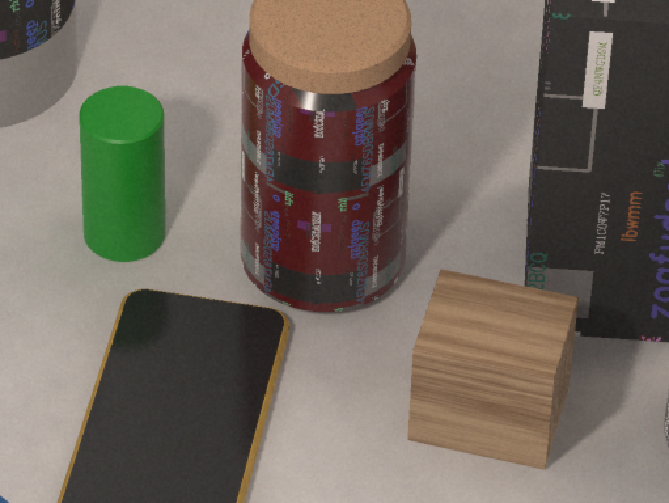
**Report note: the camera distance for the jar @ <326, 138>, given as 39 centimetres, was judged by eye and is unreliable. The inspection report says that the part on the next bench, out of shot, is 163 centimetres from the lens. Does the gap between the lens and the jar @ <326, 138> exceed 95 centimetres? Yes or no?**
yes

